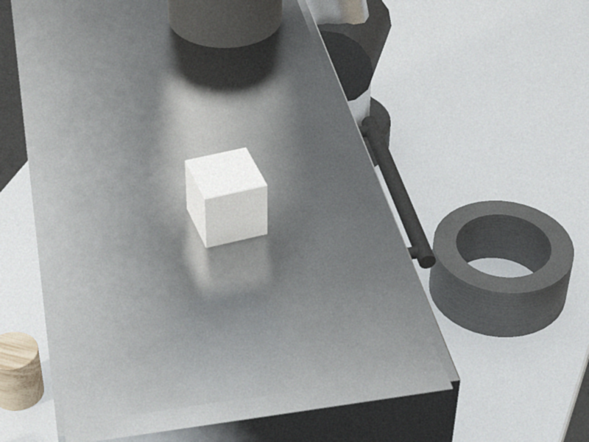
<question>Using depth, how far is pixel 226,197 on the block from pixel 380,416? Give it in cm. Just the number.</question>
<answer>14.4</answer>
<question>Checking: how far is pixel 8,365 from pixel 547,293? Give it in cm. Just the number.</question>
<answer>41.3</answer>
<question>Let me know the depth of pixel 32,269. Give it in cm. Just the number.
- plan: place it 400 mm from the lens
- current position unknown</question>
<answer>116.4</answer>
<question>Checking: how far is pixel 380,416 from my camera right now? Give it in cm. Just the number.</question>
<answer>68.8</answer>
